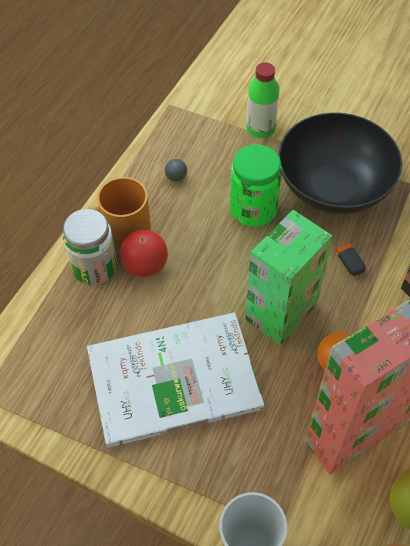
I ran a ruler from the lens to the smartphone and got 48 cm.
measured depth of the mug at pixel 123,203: 123 cm.
